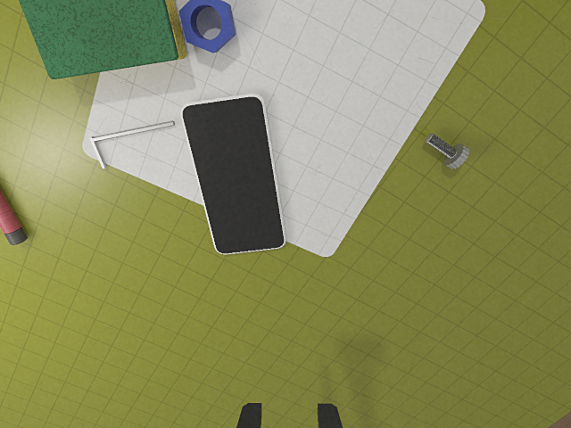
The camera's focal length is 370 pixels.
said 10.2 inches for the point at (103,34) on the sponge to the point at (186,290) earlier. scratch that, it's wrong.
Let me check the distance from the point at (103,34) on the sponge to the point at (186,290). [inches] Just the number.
10.7

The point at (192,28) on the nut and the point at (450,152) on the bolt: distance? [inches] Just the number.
9.8

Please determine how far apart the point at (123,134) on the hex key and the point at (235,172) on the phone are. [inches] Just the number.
4.3

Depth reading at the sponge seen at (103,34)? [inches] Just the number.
11.1

